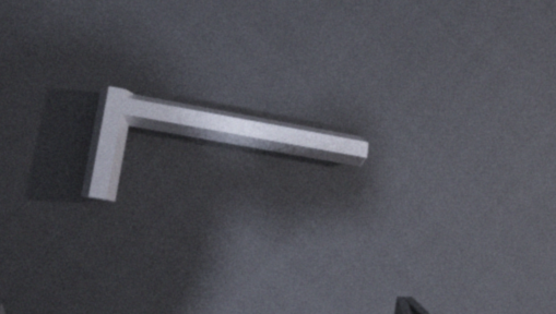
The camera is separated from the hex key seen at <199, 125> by 17 cm.
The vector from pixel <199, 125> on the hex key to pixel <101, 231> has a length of 4 cm.
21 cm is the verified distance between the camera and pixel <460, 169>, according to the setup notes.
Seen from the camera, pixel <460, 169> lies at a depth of 21 cm.
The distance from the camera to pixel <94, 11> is 19 cm.
